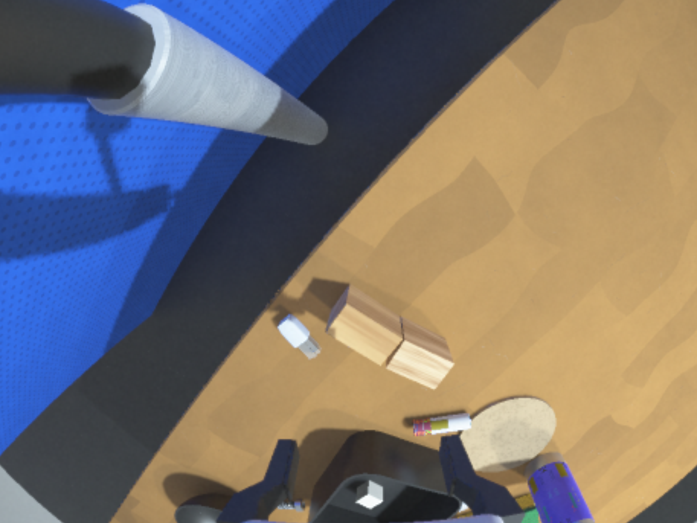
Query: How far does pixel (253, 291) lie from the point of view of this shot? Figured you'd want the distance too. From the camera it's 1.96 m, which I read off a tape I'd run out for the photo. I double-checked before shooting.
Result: 1.96 m.
